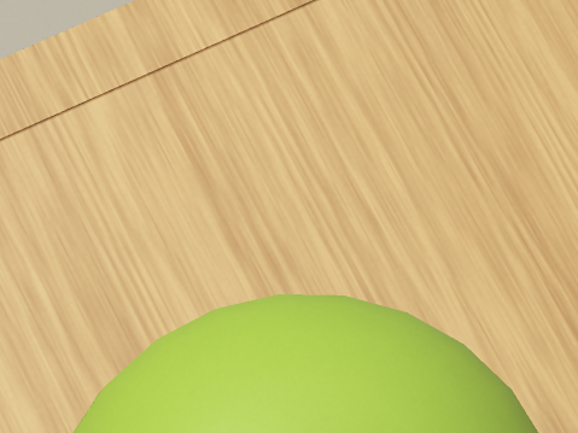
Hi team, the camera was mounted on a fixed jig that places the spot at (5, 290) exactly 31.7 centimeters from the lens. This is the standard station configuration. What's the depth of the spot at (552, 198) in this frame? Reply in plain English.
Depth: 32.2 centimeters.
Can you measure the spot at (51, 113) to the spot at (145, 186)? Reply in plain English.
I get 1.3 centimeters.
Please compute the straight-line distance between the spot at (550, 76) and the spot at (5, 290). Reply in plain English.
Straight line: 6.5 centimeters.
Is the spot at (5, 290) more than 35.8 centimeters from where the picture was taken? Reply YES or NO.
NO
